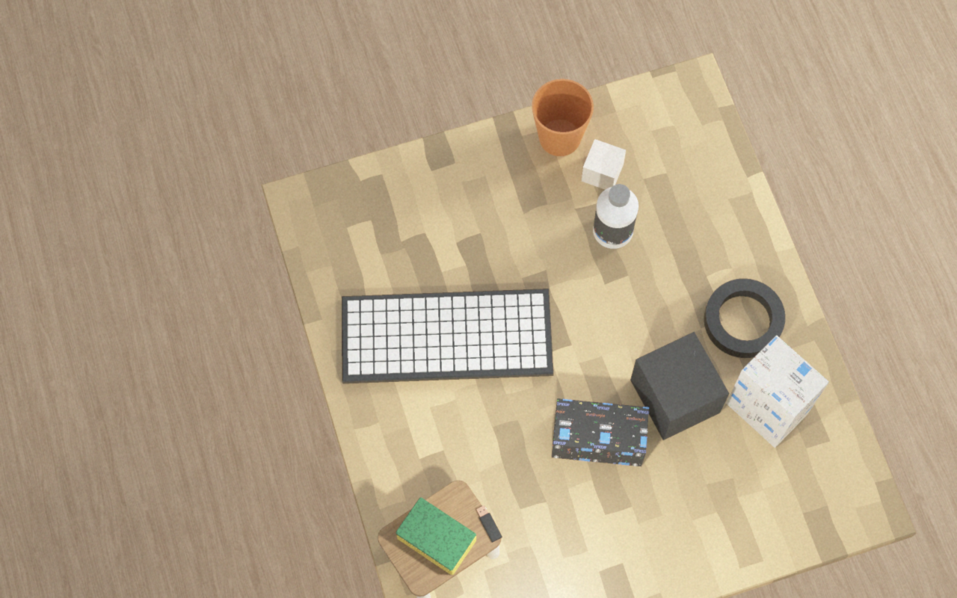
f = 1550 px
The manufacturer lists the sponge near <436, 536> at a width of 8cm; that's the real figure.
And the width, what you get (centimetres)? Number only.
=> 8
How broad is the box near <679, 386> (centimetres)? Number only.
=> 15
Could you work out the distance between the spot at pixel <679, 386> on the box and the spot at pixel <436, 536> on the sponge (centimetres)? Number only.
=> 51
